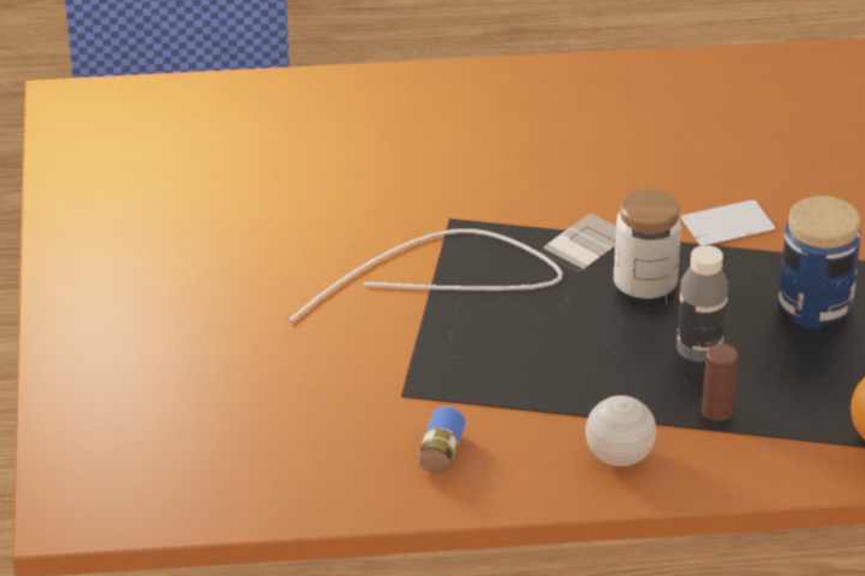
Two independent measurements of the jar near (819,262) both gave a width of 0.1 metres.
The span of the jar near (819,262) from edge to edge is 0.1 metres.
